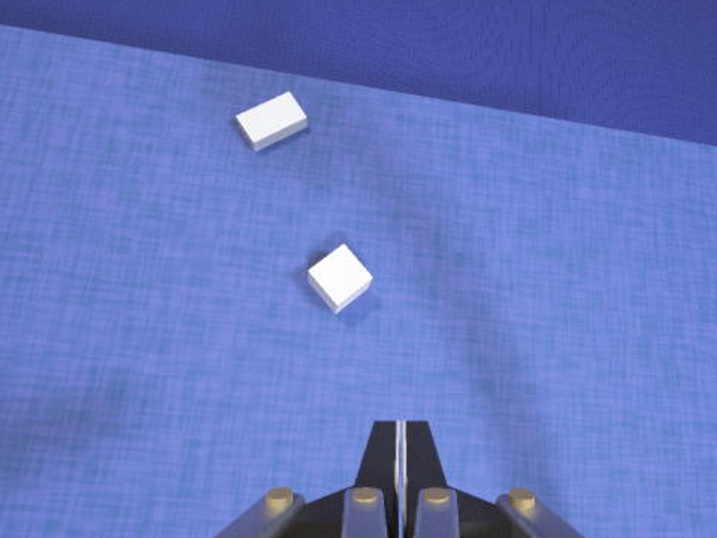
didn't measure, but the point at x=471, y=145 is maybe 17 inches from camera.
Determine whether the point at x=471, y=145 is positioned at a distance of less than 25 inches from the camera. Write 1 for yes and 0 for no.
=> 1
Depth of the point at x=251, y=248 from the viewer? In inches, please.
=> 18.5 inches.
